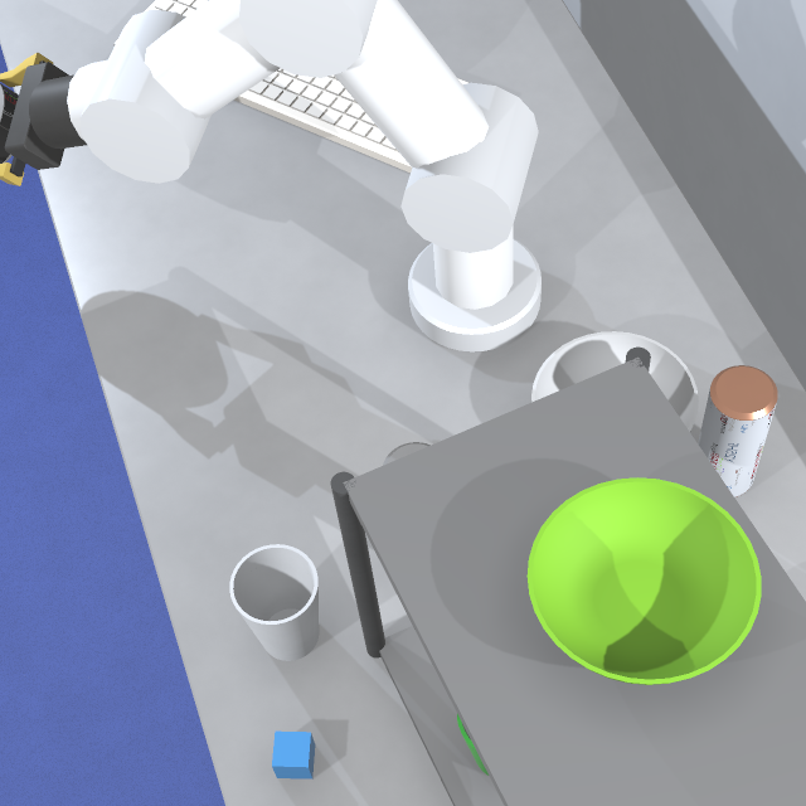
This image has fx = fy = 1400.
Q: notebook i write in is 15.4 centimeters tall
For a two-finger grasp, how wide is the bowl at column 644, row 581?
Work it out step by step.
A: Depth ≈ 85.0 cm
Endpoints: (528, 581), (761, 581)
Apparent span = 761 - 528 = 233 px
Actual span = depth * apparent span / focal length = 85.0 * 233 / 1400 = 14.1 cm
